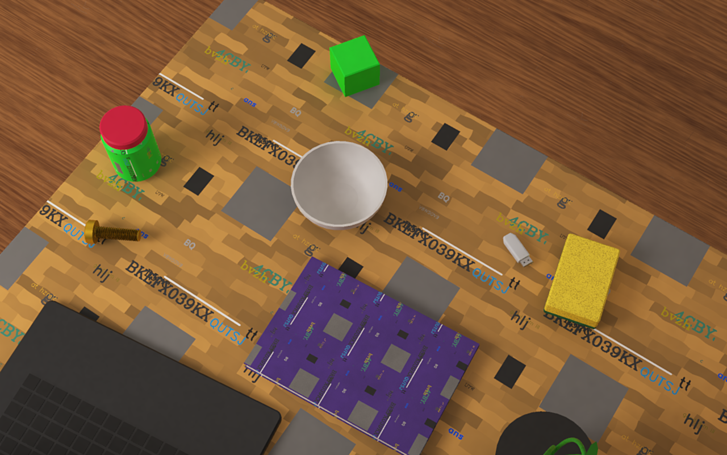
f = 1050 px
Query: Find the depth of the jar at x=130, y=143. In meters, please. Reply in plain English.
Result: About 1.3 m.
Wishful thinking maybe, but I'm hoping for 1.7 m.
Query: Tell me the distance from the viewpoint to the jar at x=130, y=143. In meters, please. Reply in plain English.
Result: I'd estimate 1.3 m.
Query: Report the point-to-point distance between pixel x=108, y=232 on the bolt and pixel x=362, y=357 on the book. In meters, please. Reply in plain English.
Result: Just about 0.4 m.
